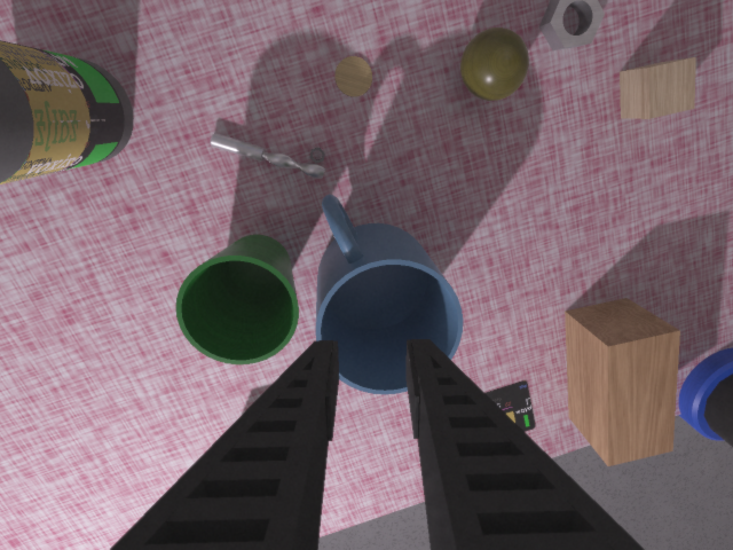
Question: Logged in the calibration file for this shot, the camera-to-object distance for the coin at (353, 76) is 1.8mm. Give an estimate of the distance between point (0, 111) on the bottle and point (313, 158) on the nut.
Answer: 171mm

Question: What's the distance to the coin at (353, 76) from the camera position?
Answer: I think there's been a mix-up: it looks like 306mm, not 1.8mm.

